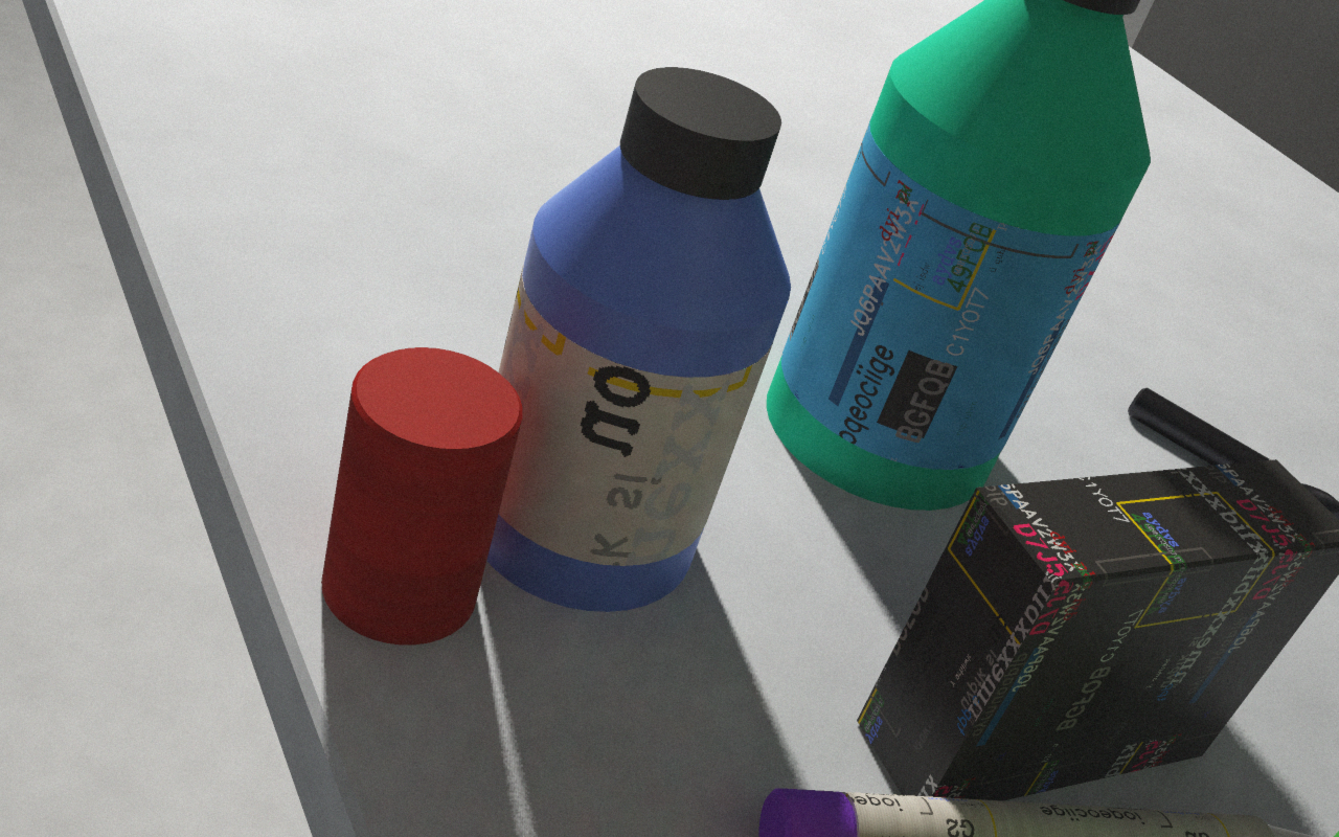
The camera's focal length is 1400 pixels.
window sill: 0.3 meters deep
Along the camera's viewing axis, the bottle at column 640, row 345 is 0.277 meters out.
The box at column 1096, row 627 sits 0.272 meters from the camera.
